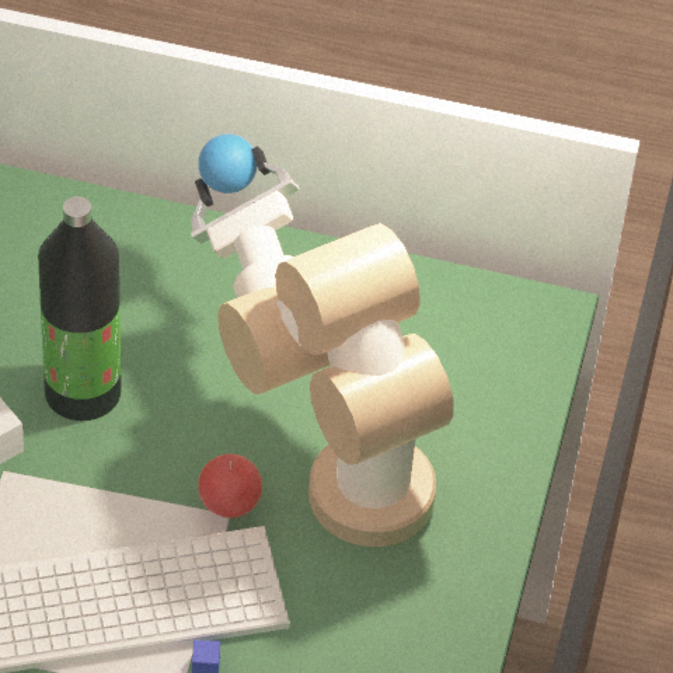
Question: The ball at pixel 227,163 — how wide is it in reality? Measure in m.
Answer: 0.06 metres

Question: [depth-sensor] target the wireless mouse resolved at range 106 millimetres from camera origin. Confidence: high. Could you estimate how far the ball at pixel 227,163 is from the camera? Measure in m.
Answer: 3.03 metres

